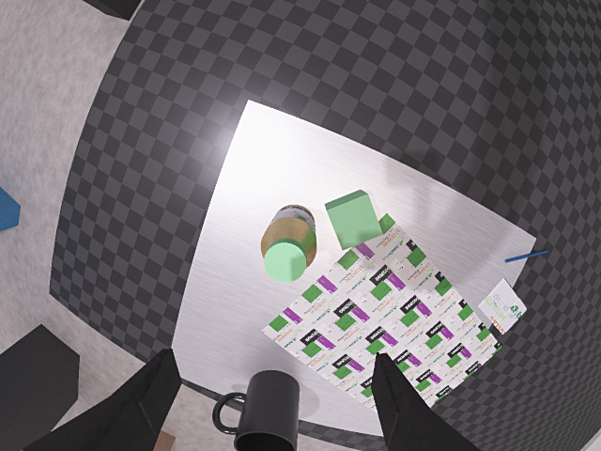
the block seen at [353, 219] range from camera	11 in
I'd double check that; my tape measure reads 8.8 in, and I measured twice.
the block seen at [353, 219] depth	8.8 in
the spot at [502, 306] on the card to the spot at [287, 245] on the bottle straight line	10.7 in
